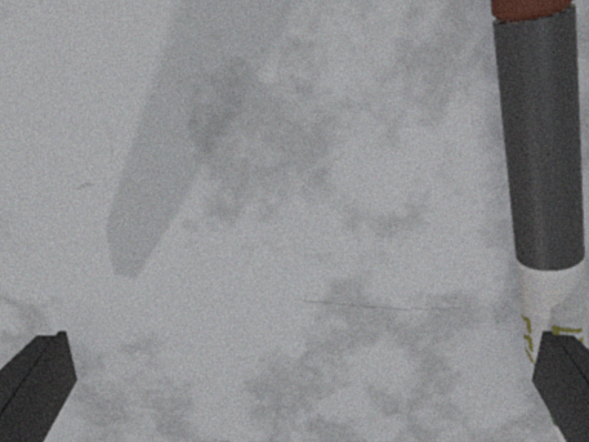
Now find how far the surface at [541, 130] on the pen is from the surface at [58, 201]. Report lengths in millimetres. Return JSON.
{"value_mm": 74}
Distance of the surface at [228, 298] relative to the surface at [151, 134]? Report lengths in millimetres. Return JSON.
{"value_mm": 32}
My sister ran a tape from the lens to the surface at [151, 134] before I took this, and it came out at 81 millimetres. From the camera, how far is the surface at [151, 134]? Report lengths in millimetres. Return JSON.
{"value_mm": 81}
